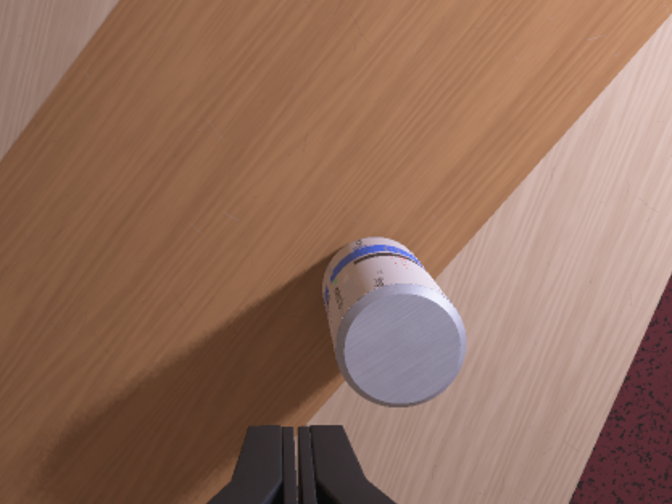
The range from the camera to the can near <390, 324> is 38.3 cm.
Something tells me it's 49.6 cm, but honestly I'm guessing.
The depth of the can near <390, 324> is 38.3 cm.
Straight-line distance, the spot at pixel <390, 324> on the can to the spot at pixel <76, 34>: 25.8 cm.
